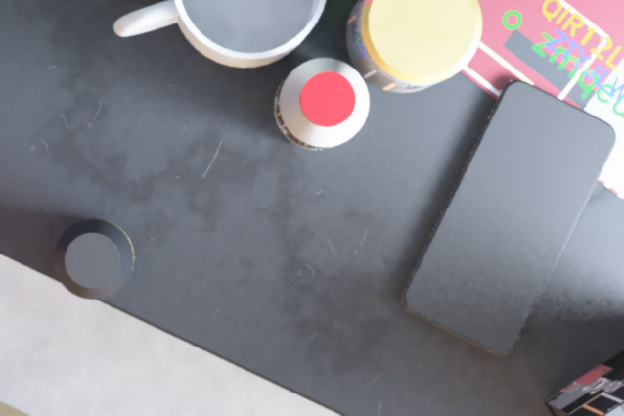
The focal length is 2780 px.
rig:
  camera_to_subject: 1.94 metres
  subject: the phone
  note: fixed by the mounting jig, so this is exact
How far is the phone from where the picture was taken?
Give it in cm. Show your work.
Distance from the camera = 194.0 cm (given)
There's nothing to calculate: the depth is 194.0 cm.
